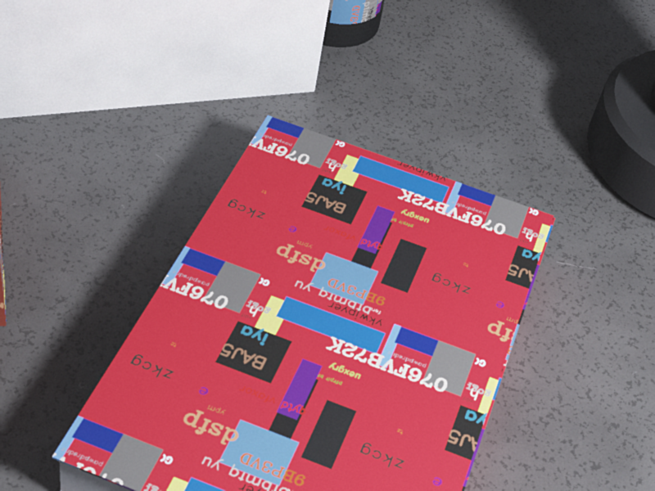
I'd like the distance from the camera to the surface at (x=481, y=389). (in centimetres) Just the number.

45.7

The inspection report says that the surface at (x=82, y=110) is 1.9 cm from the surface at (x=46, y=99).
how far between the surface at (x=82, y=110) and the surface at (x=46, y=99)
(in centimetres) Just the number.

1.9

